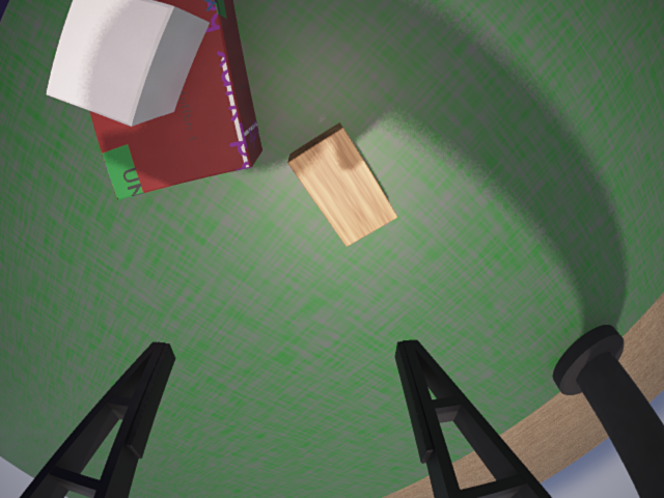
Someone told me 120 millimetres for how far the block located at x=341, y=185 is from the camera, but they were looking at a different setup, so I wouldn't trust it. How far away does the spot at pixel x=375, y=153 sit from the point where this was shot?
Roughly 179 millimetres.
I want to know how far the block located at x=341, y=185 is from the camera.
Roughly 165 millimetres.
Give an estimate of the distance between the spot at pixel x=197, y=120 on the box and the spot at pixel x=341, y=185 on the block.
Roughly 75 millimetres.
